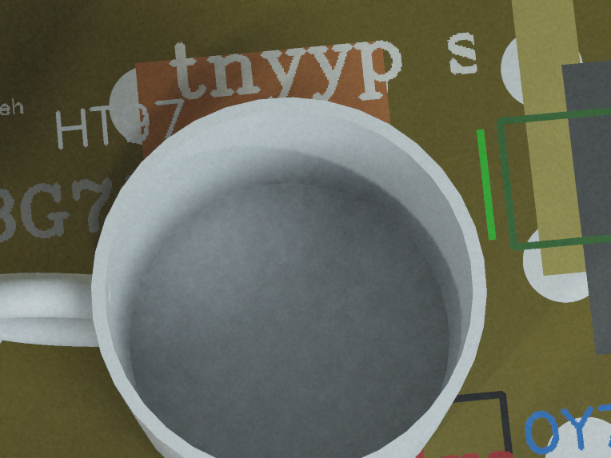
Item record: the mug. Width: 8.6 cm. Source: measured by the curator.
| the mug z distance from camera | 55.5 cm |
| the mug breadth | 8.6 cm |
